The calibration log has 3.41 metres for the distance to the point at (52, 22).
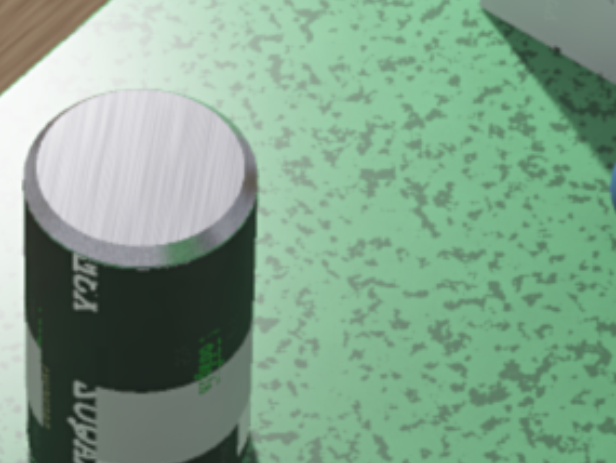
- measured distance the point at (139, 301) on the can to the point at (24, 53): 1.6 metres
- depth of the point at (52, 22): 3.41 metres
